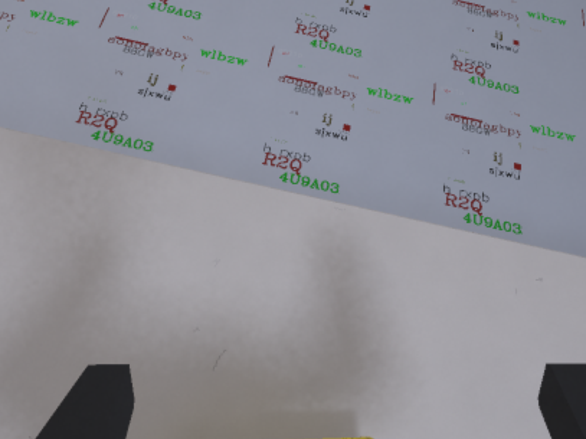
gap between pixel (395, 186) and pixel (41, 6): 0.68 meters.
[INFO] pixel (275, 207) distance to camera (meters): 0.28
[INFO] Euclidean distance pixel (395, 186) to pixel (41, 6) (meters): 0.68
